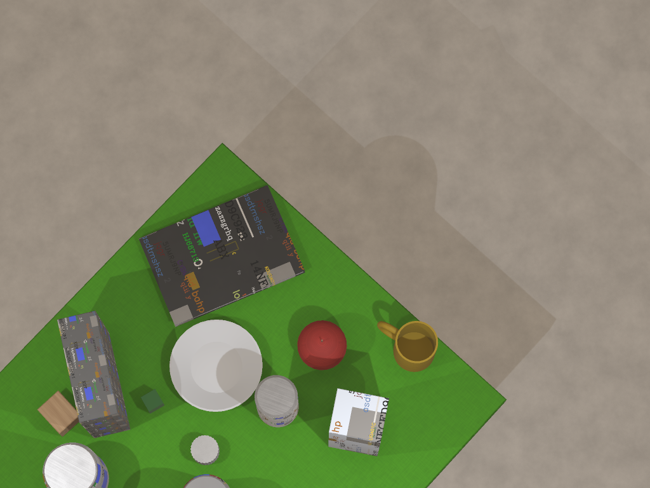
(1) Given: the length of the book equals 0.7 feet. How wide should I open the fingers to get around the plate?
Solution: 0.5 feet
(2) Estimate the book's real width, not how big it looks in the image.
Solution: 0.5 feet wide.
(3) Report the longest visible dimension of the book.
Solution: It's 0.7 feet long.
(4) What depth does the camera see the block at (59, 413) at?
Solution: Depth: 9.7 feet.
